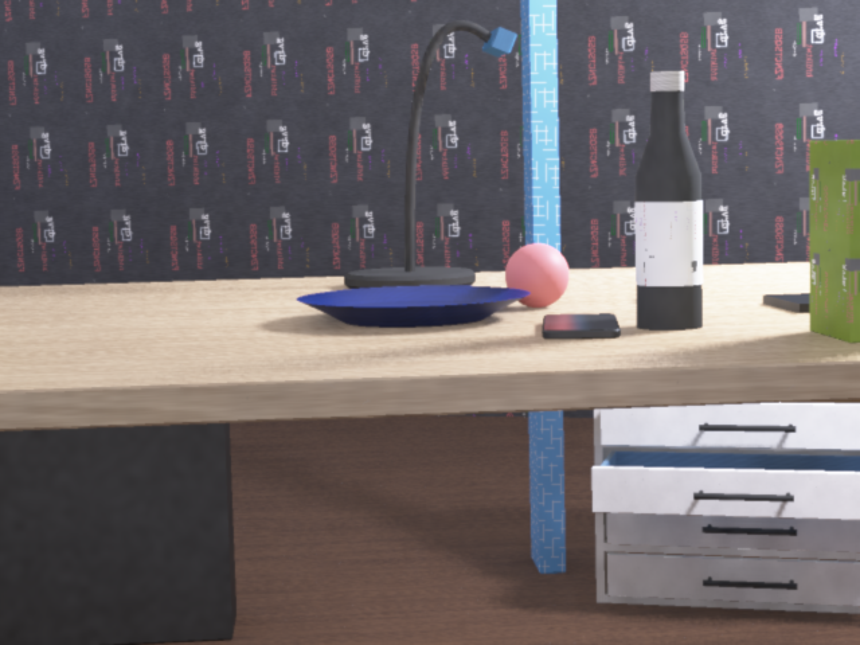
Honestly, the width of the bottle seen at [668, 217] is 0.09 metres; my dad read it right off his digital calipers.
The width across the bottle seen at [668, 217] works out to 0.09 metres.
